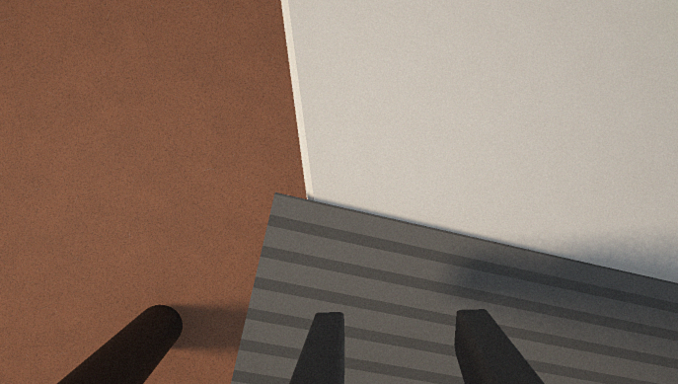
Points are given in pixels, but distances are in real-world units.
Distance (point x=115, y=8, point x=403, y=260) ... 93cm.
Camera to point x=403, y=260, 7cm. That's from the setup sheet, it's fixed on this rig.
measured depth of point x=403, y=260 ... 7cm.
